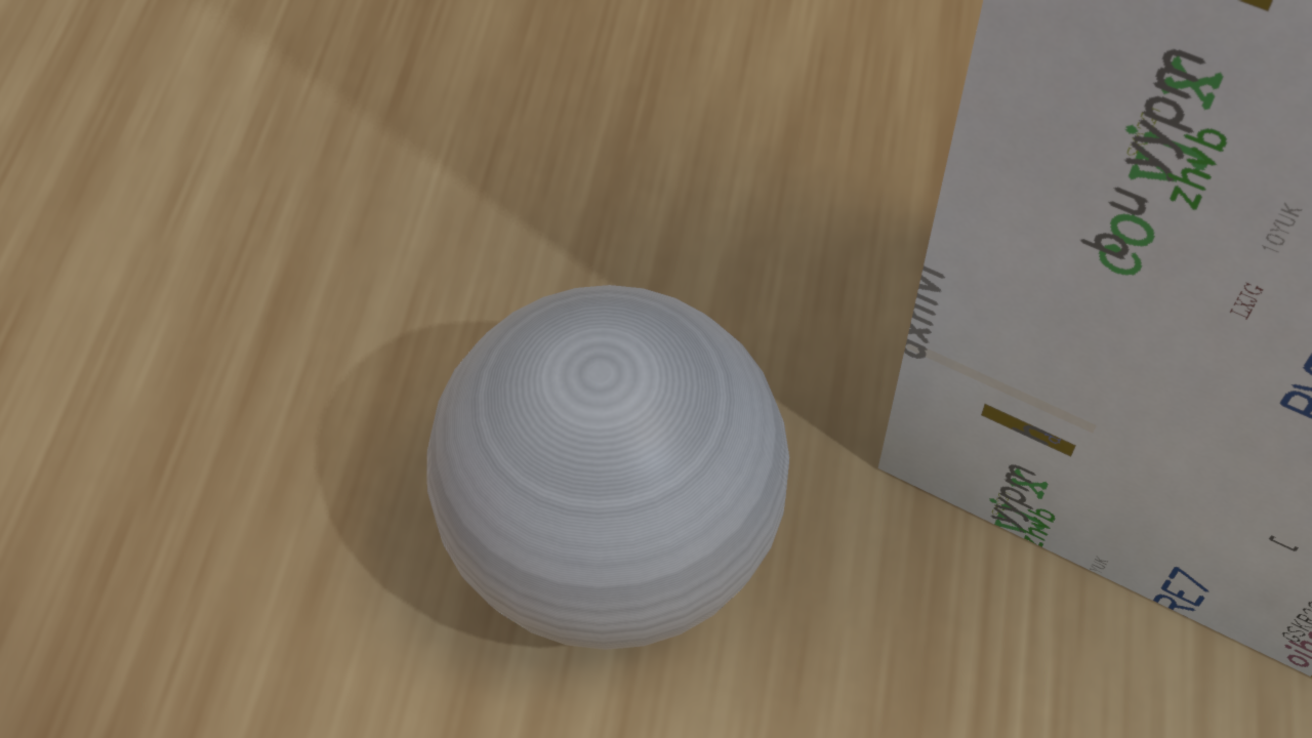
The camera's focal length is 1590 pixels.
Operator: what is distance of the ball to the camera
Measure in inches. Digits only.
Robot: 8.7
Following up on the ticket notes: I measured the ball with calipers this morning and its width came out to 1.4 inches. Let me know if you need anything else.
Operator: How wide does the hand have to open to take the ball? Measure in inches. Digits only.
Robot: 1.4
